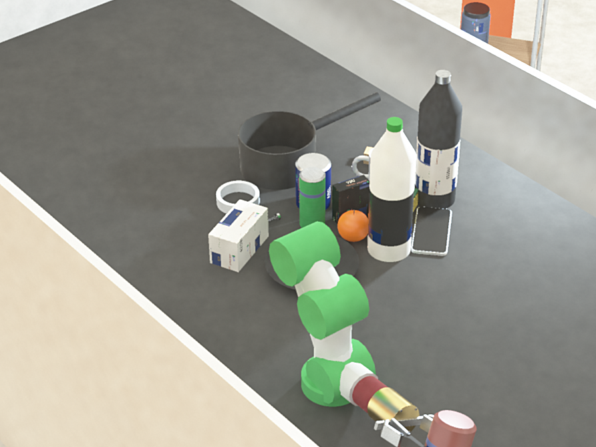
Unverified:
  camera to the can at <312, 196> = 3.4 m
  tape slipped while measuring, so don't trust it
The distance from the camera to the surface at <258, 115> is 3 m.
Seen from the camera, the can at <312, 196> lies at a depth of 2.8 m.
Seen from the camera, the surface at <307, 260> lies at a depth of 2.3 m.
